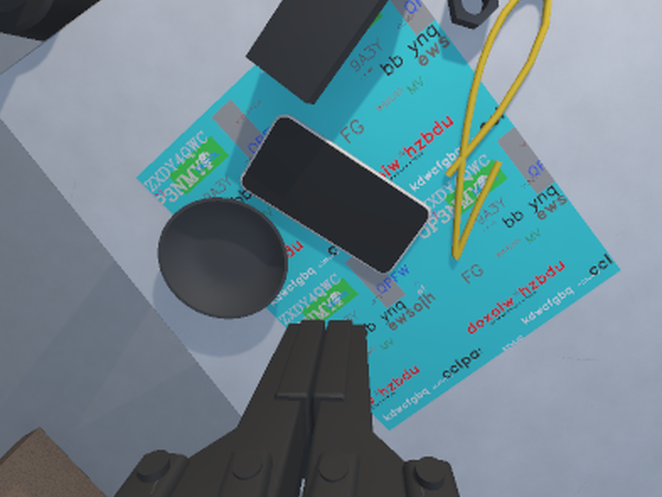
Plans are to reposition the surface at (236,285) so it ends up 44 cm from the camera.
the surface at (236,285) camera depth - 36 cm
